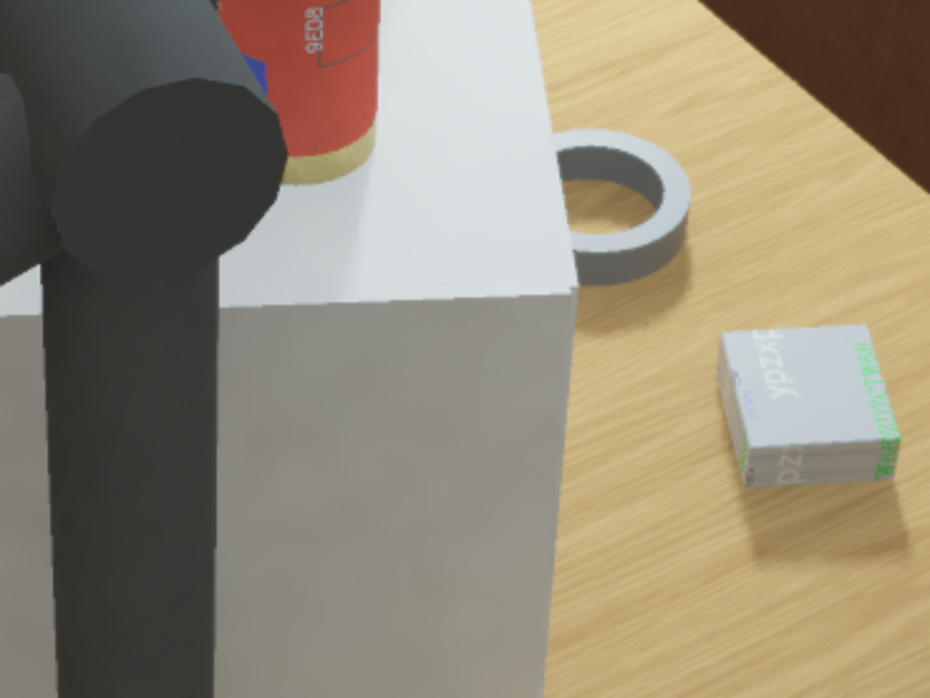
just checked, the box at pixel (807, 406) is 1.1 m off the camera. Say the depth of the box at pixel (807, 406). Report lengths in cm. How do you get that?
Depth ~ 110.0 cm (from the question)
There's nothing to calculate: the depth is 110.0 cm.
